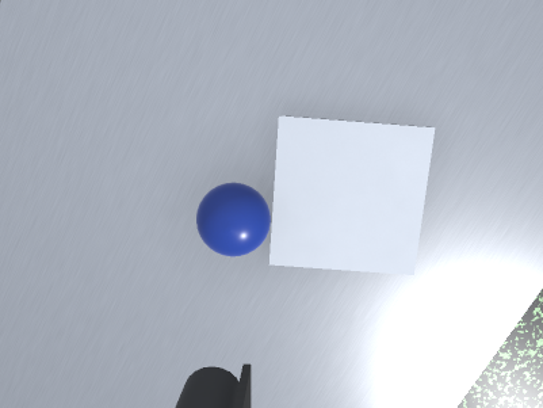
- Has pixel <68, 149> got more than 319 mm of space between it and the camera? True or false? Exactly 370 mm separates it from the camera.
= true
